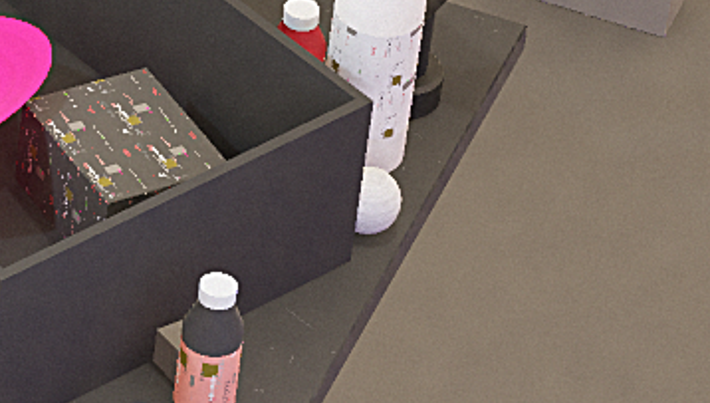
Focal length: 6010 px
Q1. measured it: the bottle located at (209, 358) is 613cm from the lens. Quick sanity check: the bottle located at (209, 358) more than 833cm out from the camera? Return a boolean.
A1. false

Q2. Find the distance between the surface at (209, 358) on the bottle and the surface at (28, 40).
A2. 53cm

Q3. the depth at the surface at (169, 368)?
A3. 625cm

